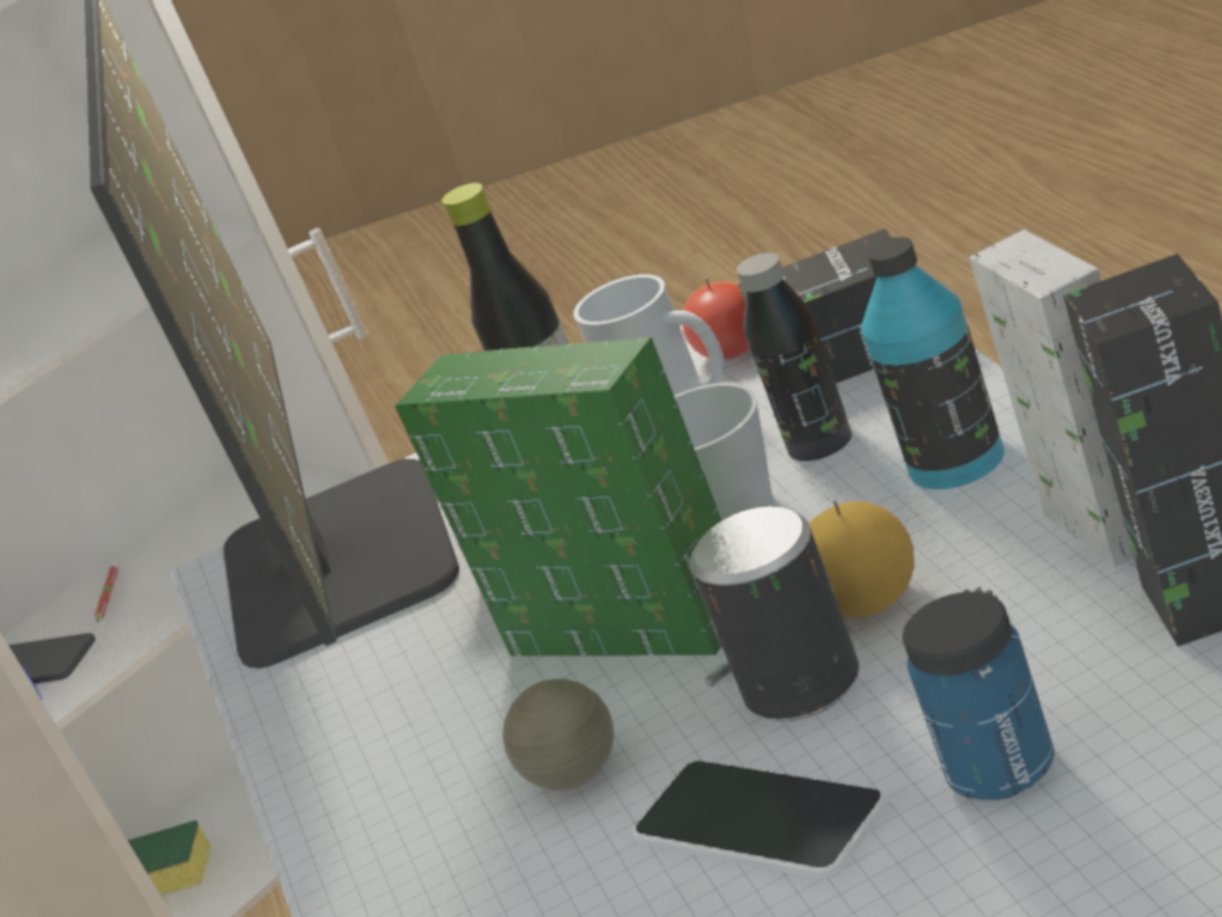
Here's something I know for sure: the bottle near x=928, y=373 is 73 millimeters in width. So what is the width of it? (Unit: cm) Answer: 7.3 centimetres.
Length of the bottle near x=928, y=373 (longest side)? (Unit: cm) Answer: 19.6 centimetres.
